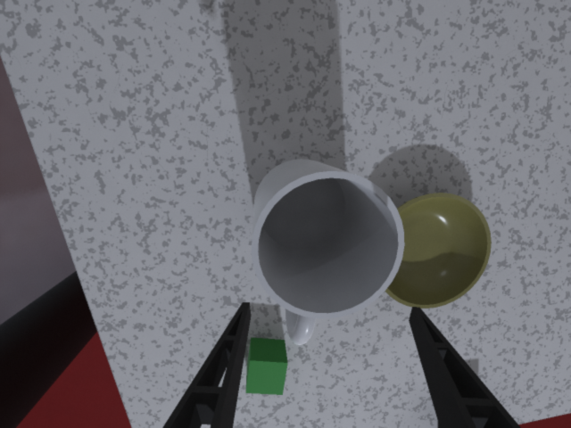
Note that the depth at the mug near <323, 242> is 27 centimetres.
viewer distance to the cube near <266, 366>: 26.2 centimetres
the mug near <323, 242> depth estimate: 27 centimetres
